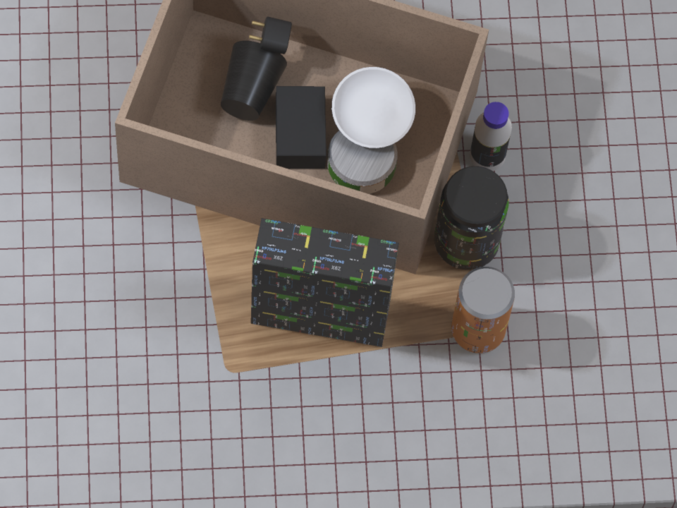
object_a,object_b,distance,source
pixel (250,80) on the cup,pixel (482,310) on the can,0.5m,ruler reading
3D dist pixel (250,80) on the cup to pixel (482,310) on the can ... 0.5m
